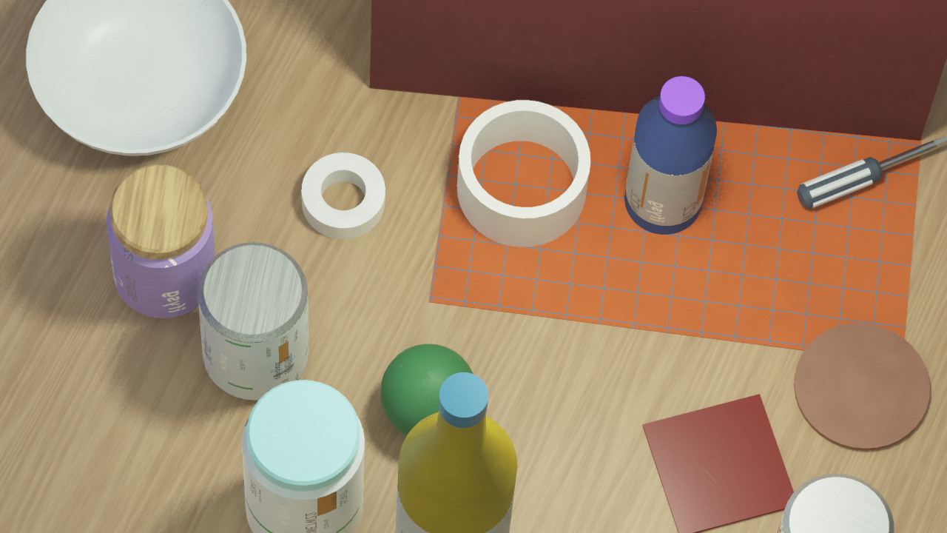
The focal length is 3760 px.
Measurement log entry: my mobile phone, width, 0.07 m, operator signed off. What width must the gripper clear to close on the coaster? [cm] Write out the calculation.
Distance ≈ 263.0 cm
Opposite edges: (796, 370), (928, 403)
Size in the image = √((928 − 796)² + (403 − 370)²) = 136 px
Actual size = distance × size in the image / focal length = 263.0 × 136 / 3760 = 9.5 cm
